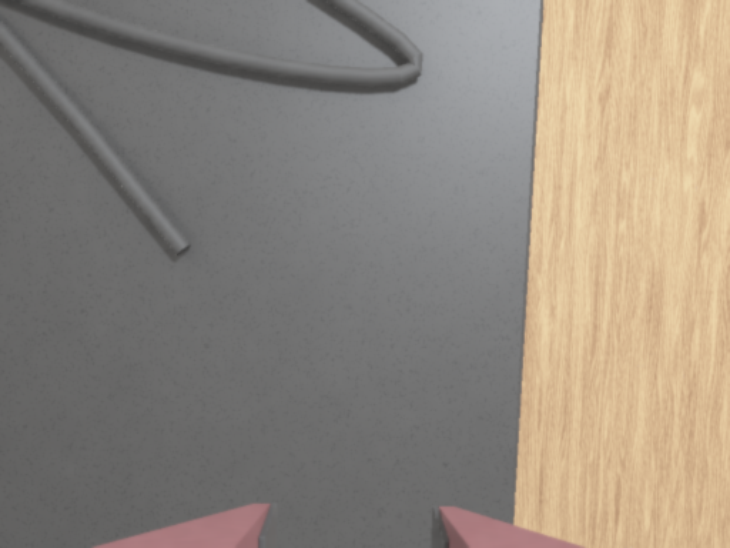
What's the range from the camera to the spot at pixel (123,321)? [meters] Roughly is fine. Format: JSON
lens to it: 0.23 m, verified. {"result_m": 0.23}
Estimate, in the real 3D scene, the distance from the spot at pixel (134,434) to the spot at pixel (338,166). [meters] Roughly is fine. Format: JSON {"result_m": 0.13}
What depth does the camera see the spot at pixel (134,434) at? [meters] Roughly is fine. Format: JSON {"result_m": 0.23}
